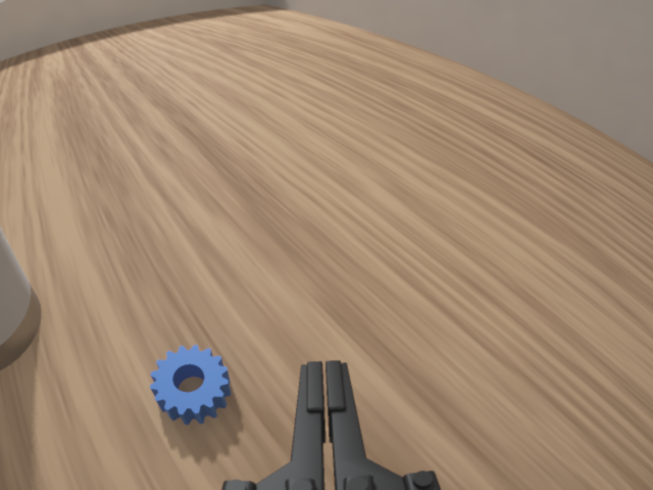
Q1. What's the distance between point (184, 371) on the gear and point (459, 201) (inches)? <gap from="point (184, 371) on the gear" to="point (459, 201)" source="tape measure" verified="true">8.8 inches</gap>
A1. 8.8 inches.

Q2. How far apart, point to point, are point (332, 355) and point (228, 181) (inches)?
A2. 6.3 inches.

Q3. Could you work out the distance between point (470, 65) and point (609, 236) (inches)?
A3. 17.1 inches.

